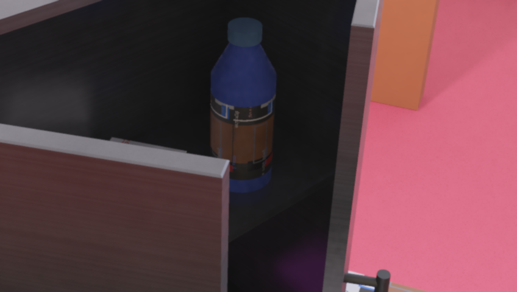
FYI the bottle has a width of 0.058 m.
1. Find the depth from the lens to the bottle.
The depth is 0.773 m.
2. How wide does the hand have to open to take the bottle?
0.058 m wide.
